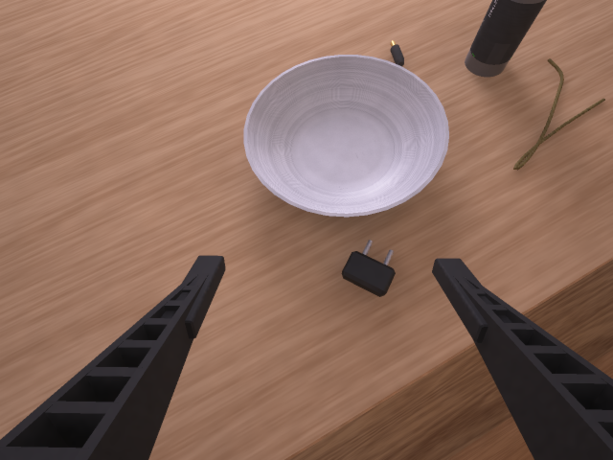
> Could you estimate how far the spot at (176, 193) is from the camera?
Its depth is about 294 mm.
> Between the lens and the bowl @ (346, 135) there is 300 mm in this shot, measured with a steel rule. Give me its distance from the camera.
The answer is 300 mm.
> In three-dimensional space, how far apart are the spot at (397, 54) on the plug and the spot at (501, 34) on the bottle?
It comes to 99 mm.
